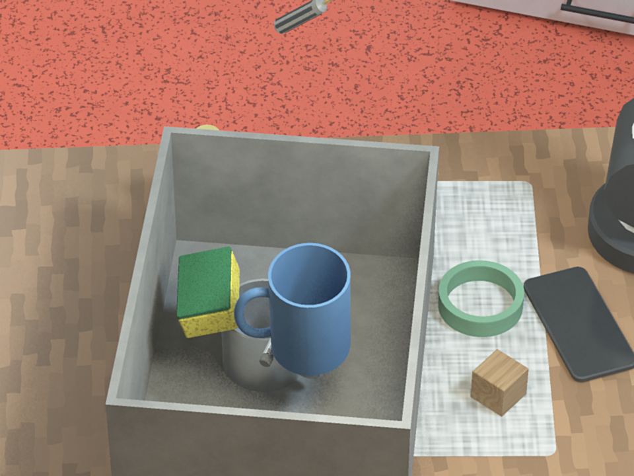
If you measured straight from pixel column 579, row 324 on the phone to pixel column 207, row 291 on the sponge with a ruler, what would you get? 0.42 meters
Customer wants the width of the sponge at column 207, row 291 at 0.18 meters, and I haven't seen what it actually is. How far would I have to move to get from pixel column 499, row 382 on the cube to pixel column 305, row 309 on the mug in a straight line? 0.26 meters
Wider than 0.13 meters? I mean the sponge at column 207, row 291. no
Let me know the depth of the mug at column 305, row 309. 2.59 meters
